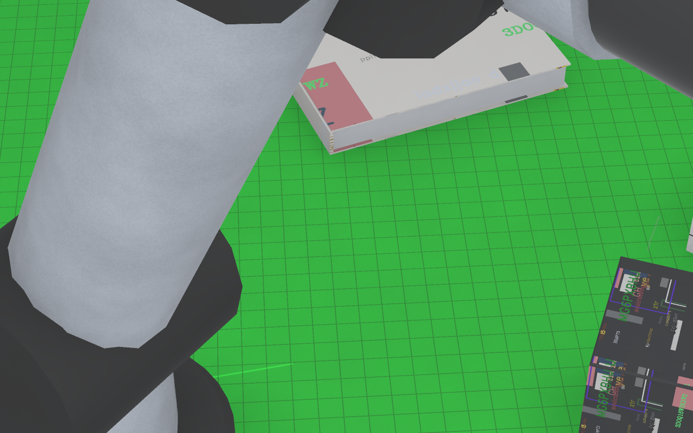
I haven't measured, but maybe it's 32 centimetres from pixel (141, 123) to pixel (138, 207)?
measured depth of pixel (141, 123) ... 48 centimetres
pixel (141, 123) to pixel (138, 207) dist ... 4 centimetres
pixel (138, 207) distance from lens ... 51 centimetres
